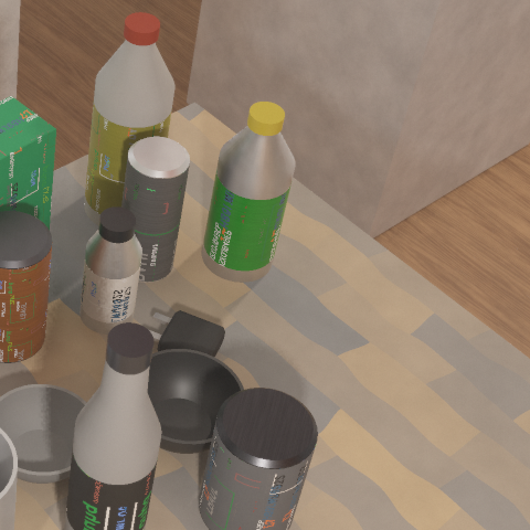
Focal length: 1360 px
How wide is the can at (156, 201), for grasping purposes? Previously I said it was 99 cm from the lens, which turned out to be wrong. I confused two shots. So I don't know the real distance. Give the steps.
Depth ≈ 117.6 cm
Opposite edges: (121, 205), (180, 213)
Size in the image = √((180 - 121)² + (213 - 205)²) = 60 px
Real size = depth · size in the image / focal length = 117.6 · 60 / 1360 = 5.2 cm
